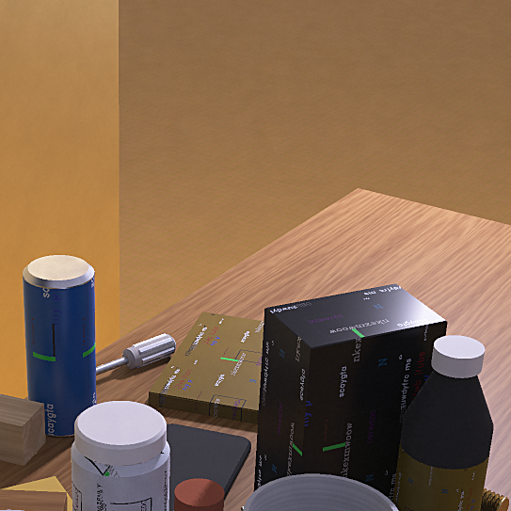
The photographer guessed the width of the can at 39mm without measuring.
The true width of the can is 52mm.
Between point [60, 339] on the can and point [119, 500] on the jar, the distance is 209mm.
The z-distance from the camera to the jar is 800mm.
